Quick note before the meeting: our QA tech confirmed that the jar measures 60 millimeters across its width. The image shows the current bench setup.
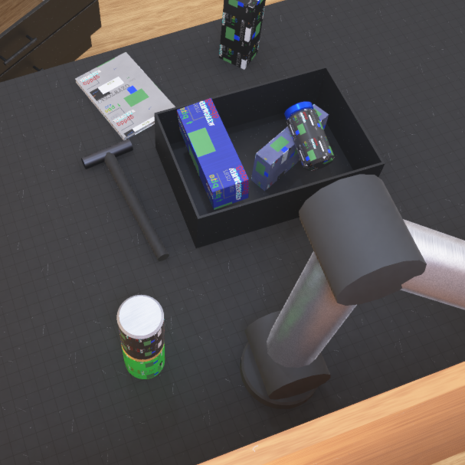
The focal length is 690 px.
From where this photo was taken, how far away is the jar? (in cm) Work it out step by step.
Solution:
Physical span ≈ 6.0 cm (your figure)
Edge pixels: (293, 142), (323, 130)
Span in pixels = √((323 - 293)² + (142 - 130)²) = 32 px
Depth = focal length · physical span / span in pixels = 690 · 6.0 / 32 = 129.4 cm
